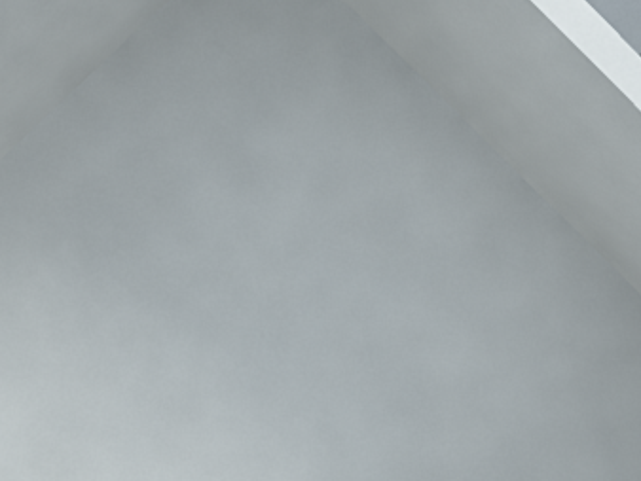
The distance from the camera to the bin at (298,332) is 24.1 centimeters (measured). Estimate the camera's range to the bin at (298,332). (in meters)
0.241

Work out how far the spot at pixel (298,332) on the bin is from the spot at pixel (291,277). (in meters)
0.015

